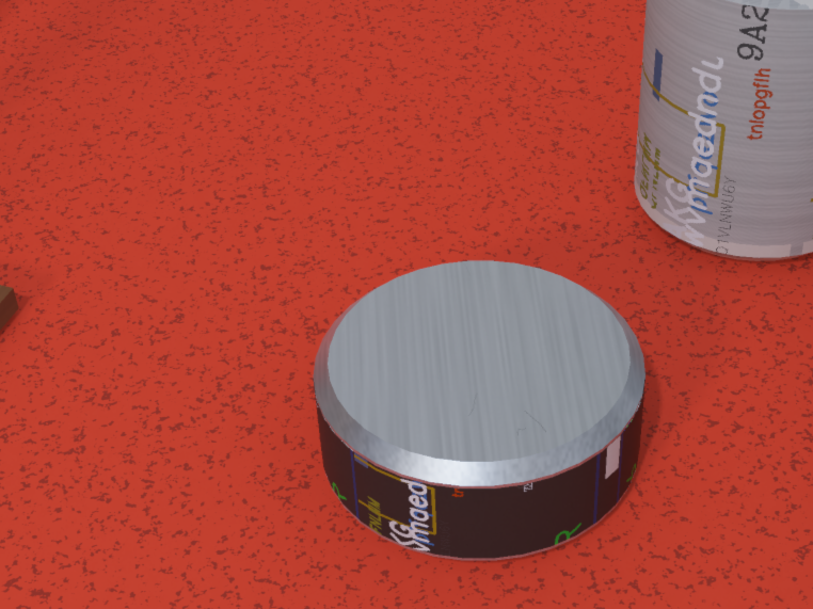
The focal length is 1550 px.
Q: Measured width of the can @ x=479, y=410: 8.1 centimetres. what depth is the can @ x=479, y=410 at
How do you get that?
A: Actual size ≈ 8.1 cm (given)
Edges: (317, 411), (642, 411)
Apparent size = 642 - 317 = 325 px
Depth = focal length * actual size / apparent size = 1550 * 8.1 / 325 = 38.6 cm
